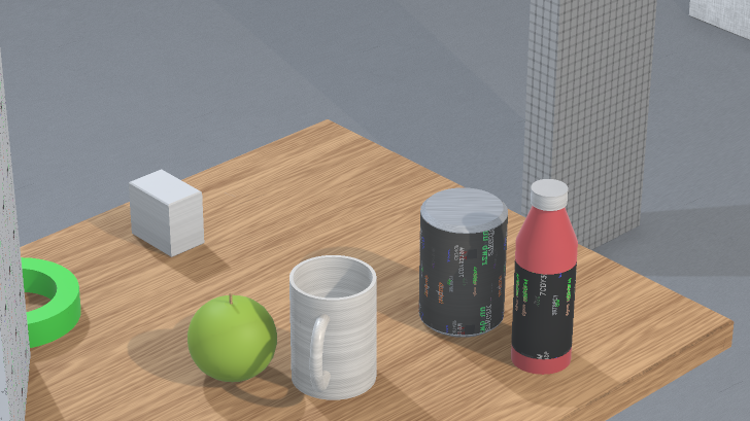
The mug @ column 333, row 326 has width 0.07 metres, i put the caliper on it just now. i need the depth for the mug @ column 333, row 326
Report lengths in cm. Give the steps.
True span ≈ 7.0 cm, as given
Opposite edges: (291, 327), (375, 327)
Apparent span = 375 - 291 = 84 px
Focal length ≈ 2230 px
Depth = focal length × true span / apparent span = 2230 × 7.0 / 84 = 185.8 cm
